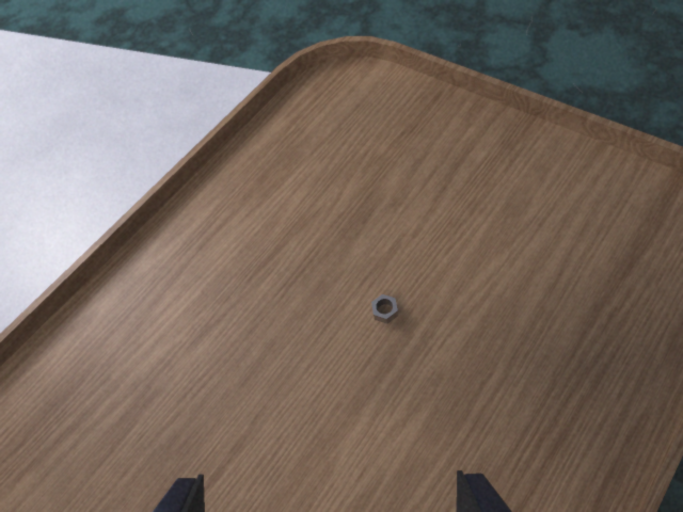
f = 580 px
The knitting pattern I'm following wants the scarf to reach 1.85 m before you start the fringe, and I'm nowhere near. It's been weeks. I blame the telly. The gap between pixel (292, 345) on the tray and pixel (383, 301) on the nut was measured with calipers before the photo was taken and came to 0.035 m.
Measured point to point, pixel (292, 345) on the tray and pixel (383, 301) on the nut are 0.035 m apart.
